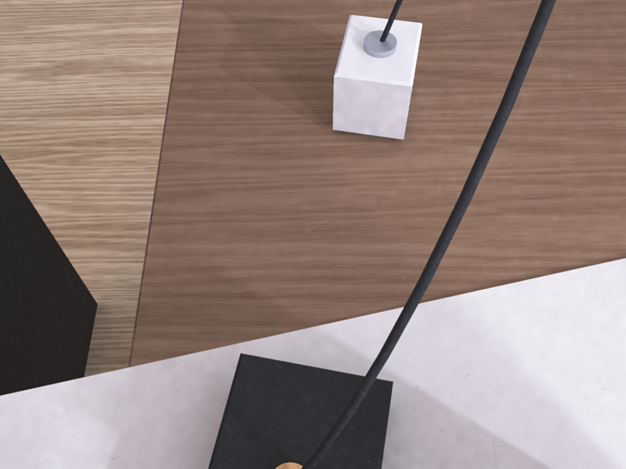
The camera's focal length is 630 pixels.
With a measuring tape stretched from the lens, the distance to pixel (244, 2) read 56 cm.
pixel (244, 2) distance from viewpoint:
56 cm
